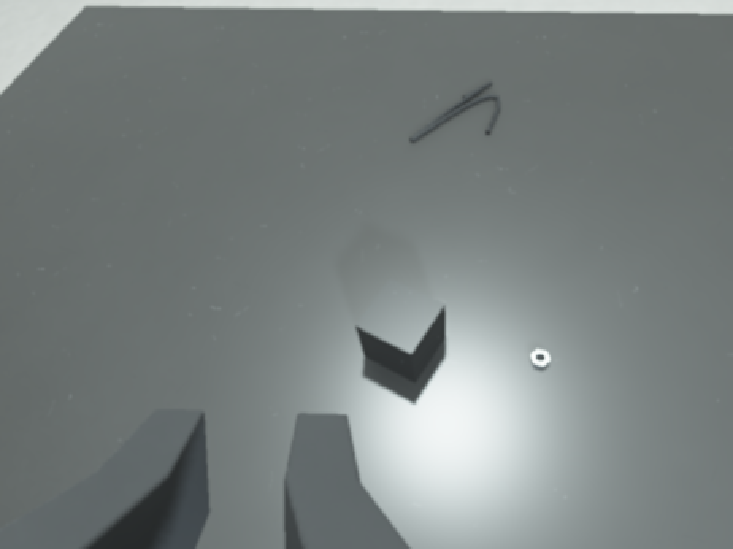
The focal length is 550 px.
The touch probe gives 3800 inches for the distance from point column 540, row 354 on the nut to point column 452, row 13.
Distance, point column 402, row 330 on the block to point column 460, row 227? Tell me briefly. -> That's roughly 5 inches.
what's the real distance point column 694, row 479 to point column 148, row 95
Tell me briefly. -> 23 inches
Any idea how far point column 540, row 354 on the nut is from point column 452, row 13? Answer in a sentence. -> It looks closer to 16 inches, so I'd double-check that 3800 inches.
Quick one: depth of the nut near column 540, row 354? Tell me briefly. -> 14 inches from the camera.
